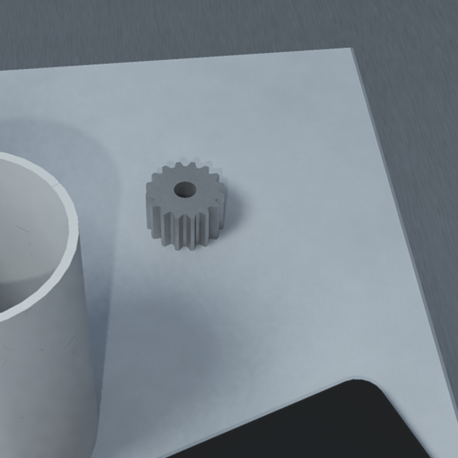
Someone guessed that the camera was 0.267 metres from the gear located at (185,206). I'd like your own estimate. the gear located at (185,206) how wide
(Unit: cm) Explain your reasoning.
Depth ≈ 52.1 cm
Edge pixels: (146, 206), (224, 206)
Size in pixels = 224 - 146 = 78 px
Focal length ≈ 1240 px
Physical size = depth * size in pixels / focal length = 52.1 * 78 / 1240 = 3.3 cm
